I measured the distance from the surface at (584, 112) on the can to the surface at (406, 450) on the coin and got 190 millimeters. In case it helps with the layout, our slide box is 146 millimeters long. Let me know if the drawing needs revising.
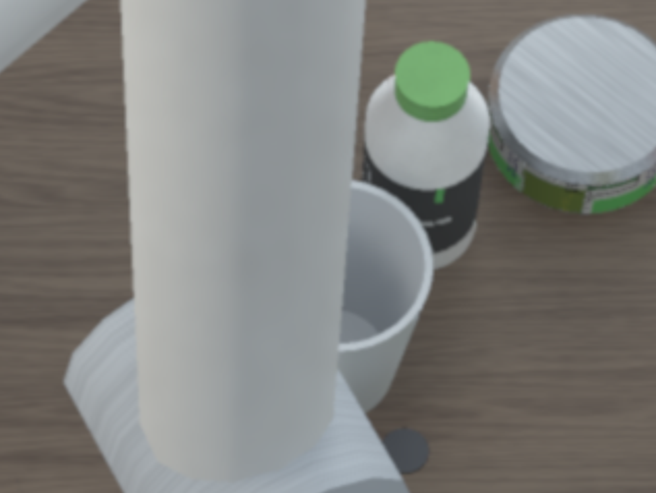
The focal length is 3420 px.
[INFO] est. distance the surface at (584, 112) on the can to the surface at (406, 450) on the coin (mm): 190
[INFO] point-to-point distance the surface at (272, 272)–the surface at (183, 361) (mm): 86
